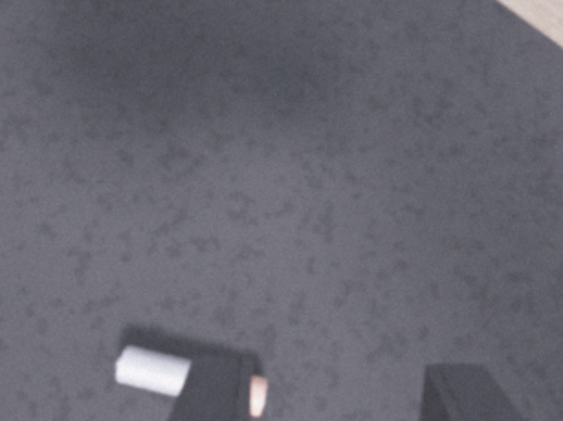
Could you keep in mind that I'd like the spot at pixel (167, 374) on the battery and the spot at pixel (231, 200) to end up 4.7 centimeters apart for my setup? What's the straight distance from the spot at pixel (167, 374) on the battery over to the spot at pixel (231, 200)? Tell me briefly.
Straight line: 6.3 centimeters.
